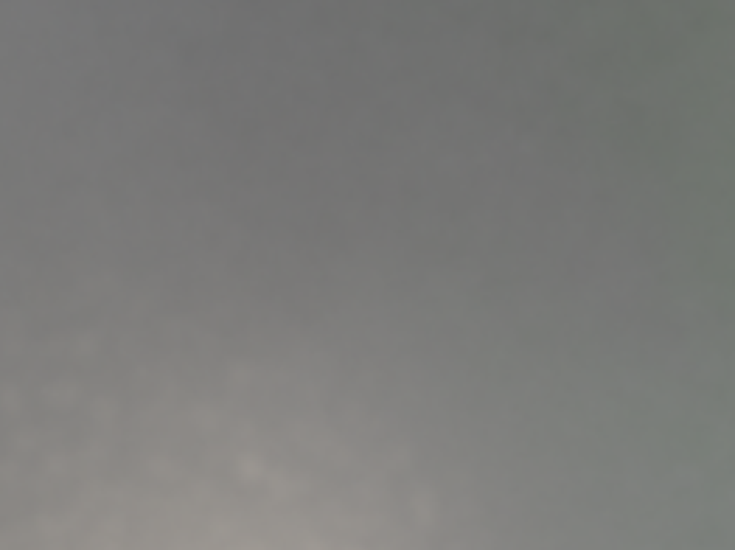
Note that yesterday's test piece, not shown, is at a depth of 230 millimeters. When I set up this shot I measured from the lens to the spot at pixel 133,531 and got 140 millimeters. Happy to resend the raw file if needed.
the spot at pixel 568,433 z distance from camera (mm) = 132
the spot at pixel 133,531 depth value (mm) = 140
